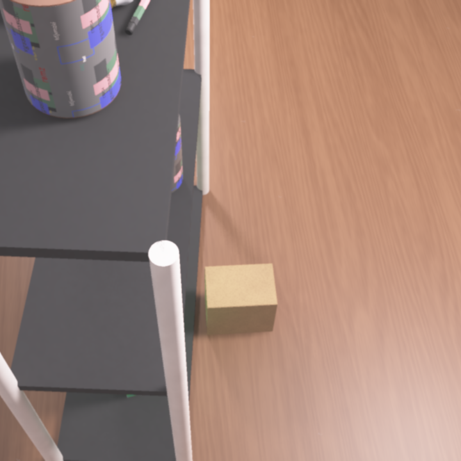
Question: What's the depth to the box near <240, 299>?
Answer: 0.929 meters

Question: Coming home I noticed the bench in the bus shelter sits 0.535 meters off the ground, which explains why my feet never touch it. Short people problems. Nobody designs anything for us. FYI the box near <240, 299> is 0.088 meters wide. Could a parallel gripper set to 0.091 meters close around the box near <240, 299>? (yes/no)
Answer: Yes

